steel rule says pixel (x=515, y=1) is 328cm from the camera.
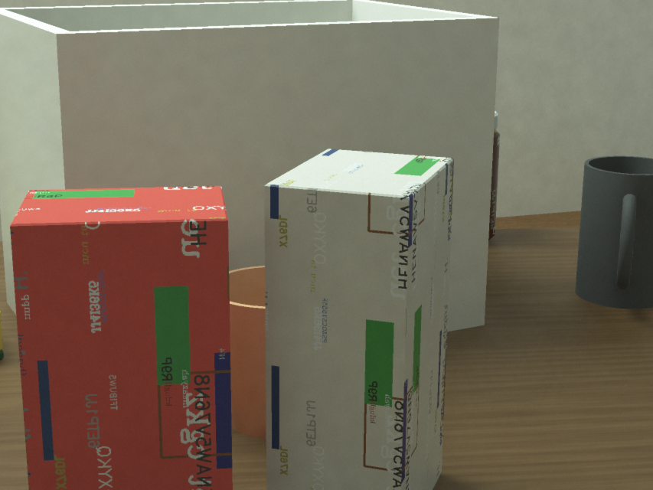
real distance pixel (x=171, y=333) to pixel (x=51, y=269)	5.2cm.
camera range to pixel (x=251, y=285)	60.6cm.
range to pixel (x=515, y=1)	328cm.
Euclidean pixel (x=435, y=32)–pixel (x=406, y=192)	25.8cm.
